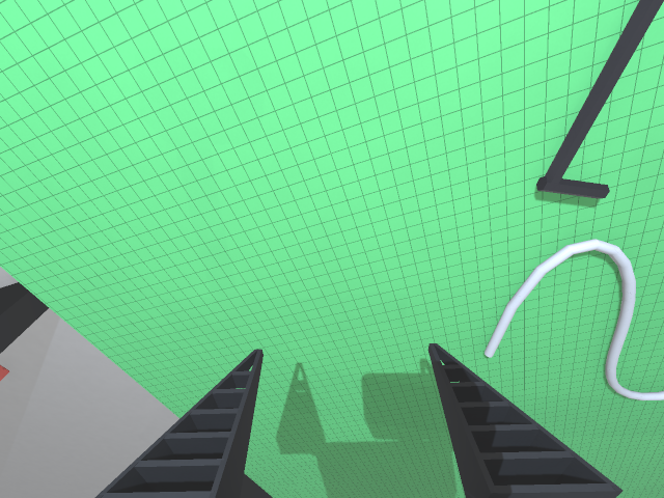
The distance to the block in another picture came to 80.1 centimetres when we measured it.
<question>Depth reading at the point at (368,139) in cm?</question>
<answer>13.5</answer>
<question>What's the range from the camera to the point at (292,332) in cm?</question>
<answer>20.6</answer>
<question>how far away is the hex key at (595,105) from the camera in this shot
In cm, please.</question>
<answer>11.9</answer>
